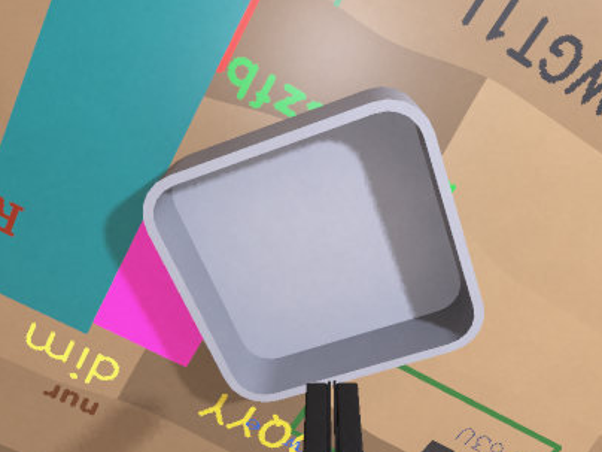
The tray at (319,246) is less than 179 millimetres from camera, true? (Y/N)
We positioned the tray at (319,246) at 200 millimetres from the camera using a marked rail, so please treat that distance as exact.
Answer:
N
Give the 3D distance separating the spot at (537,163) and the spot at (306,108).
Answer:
80 millimetres
